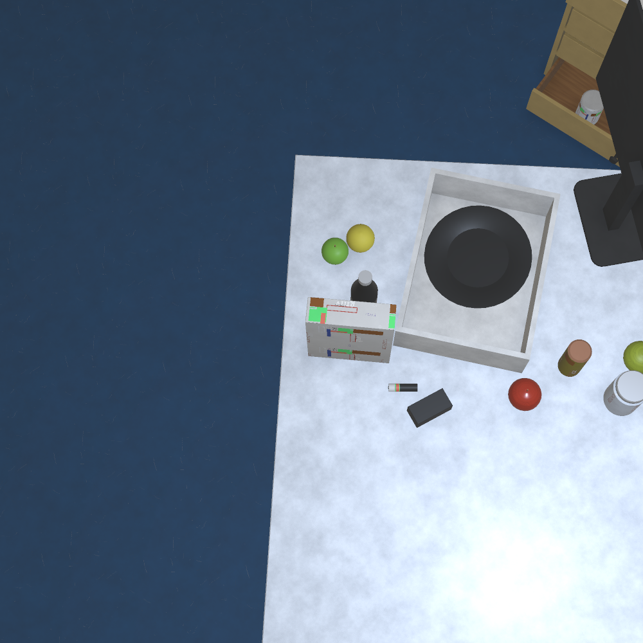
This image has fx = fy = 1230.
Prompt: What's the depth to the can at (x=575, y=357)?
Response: 2.66 m

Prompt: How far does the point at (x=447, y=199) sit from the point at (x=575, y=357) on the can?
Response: 0.51 m

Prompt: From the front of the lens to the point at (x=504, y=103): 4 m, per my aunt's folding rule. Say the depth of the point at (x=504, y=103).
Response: 4 m

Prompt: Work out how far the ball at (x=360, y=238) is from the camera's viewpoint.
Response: 2.93 m

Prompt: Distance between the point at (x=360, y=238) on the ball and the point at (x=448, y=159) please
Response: 1.11 m

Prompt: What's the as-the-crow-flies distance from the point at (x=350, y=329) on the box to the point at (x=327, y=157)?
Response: 0.59 m

